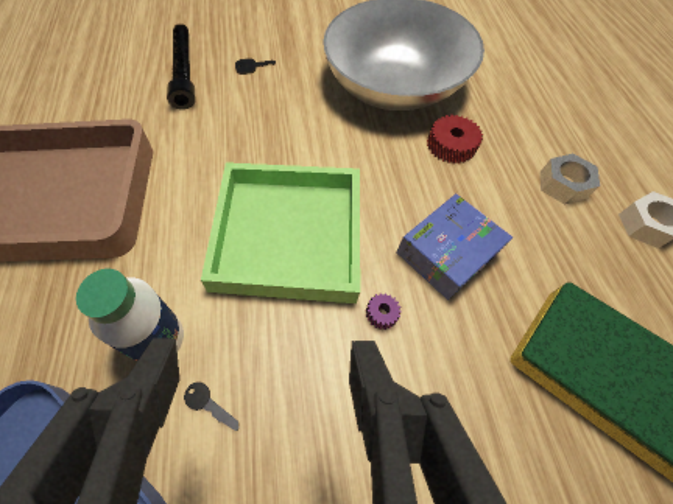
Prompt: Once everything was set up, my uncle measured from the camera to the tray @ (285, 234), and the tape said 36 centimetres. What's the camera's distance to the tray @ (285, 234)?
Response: 36 centimetres

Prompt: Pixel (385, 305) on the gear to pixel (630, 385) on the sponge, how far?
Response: Approx. 16.1 centimetres

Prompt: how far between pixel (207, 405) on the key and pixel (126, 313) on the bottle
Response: Approx. 10.3 centimetres

